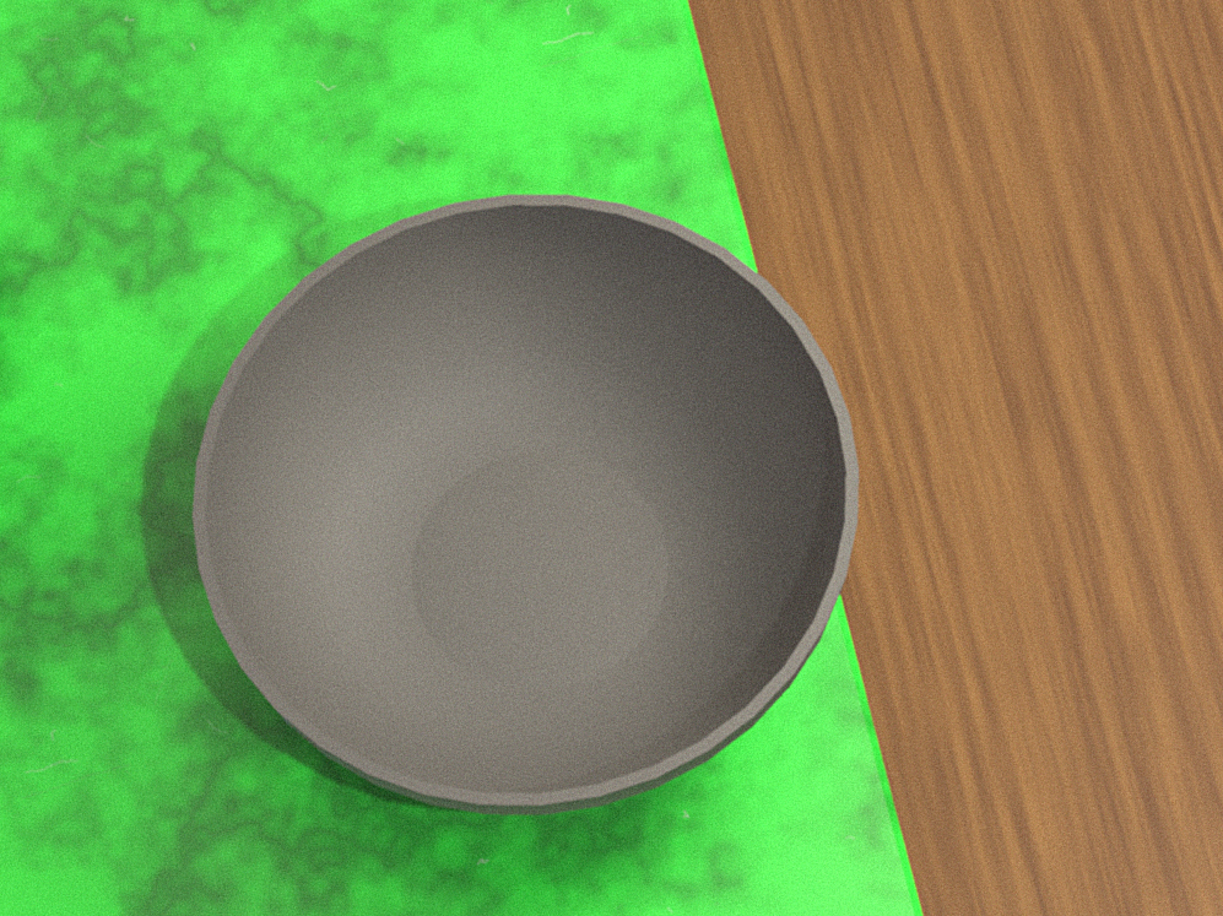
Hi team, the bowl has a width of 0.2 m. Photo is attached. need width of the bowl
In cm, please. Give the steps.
Real span ≈ 20.0 cm (given)
There's nothing to calculate: the width is 20.0 cm.
